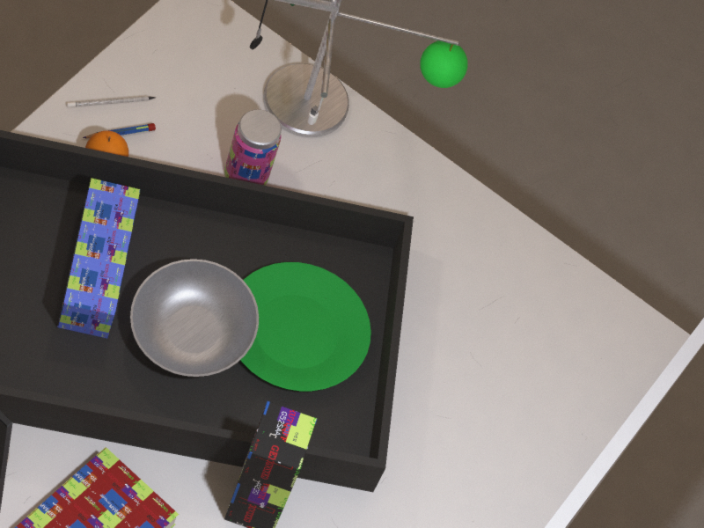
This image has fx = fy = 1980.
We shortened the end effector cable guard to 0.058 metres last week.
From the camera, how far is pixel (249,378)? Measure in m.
2.7 metres
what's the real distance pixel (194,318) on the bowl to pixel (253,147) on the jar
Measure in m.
0.25 metres
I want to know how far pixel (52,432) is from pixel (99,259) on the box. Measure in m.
0.24 metres
